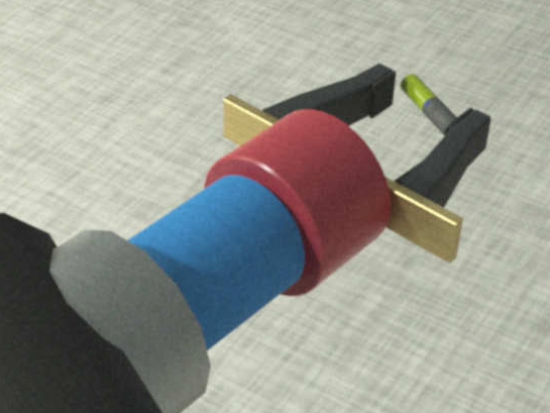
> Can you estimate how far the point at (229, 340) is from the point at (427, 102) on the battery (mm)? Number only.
354
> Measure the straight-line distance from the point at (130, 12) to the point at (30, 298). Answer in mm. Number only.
847
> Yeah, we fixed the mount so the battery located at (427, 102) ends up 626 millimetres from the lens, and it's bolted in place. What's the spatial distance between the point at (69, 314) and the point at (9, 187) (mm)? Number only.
682
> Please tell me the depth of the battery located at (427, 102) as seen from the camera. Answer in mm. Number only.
626
